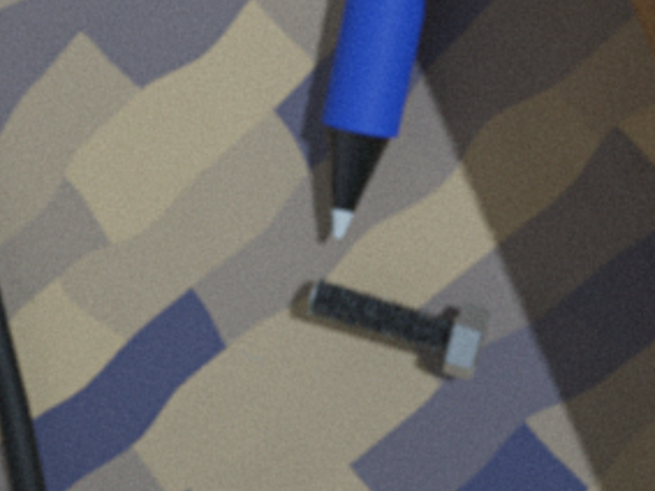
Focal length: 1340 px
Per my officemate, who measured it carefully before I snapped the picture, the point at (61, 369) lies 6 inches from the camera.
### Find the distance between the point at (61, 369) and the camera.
6 inches

